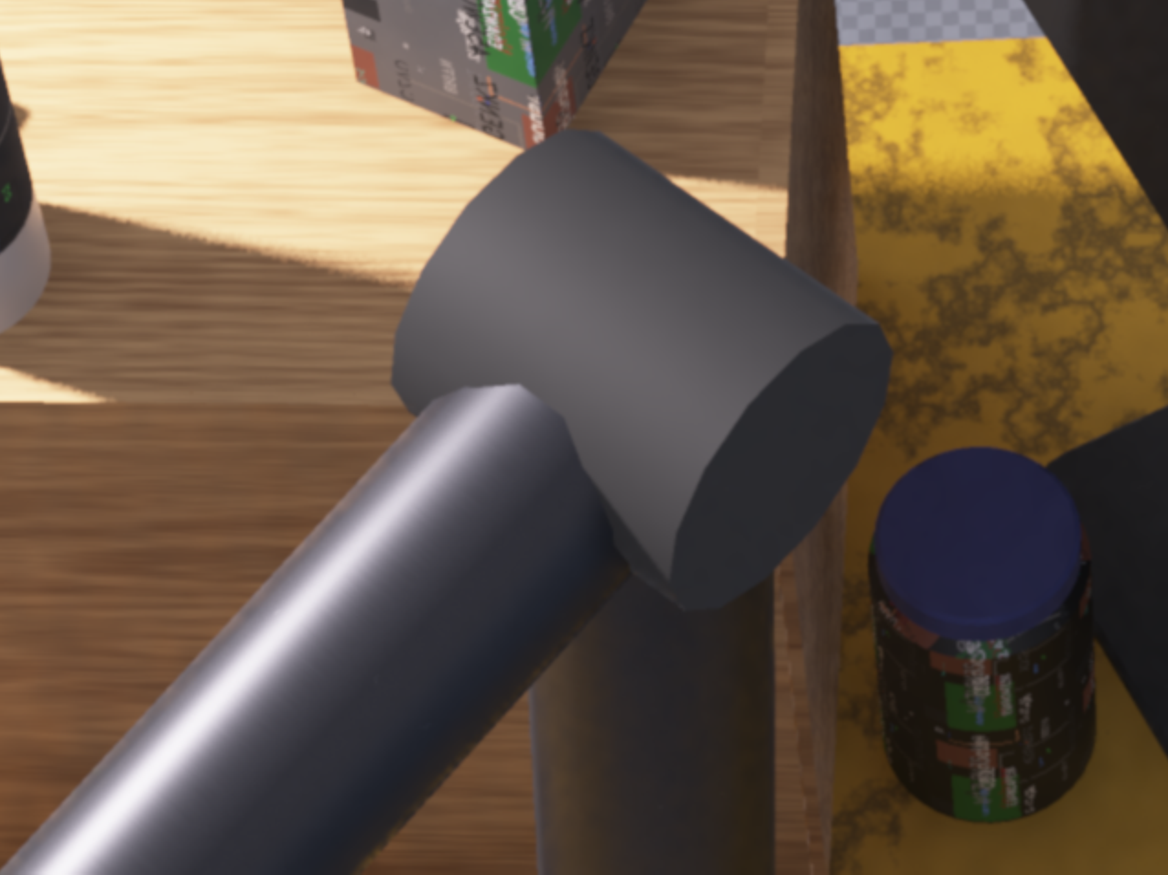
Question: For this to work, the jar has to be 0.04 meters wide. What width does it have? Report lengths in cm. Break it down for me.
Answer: Depth ≈ 241.9 cm
Edge pixels: (873, 640), (1091, 629)
Span in pixels = √((1091 − 873)² + (640 − 629)²) = 218 px
Focal length ≈ 7020 px
True span = depth × span in pixels ÷ focal length = 241.9 × 218 ÷ 7020 = 7.5 cm
